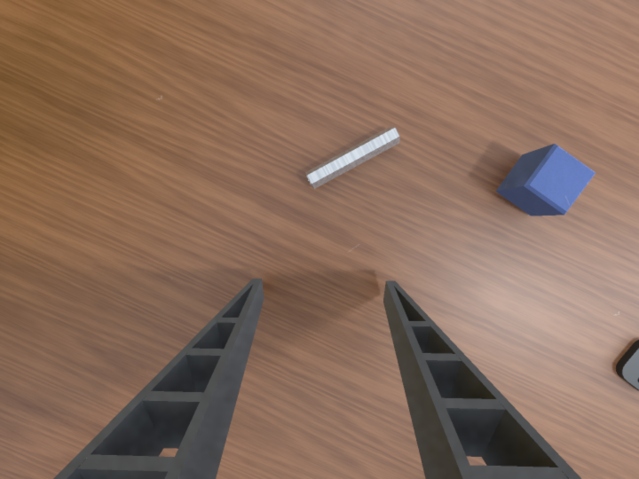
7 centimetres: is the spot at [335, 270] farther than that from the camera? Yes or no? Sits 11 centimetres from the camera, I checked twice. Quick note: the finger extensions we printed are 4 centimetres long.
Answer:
yes
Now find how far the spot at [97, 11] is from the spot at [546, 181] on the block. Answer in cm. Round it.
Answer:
17 centimetres
